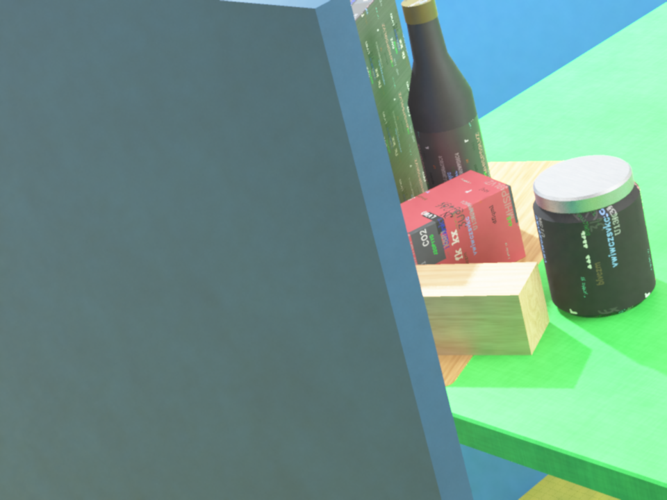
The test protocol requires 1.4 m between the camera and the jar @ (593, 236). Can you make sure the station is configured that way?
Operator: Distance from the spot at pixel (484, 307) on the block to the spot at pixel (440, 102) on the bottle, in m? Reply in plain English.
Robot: Straight-line distance, the spot at pixel (440, 102) on the bottle to the spot at pixel (484, 307) on the block: 0.236 m.
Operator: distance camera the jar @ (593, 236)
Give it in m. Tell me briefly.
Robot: The camera is separated from the jar @ (593, 236) by 1.277 m.
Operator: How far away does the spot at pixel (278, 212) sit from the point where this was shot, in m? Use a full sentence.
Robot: The spot at pixel (278, 212) is at a depth of 0.777 m.
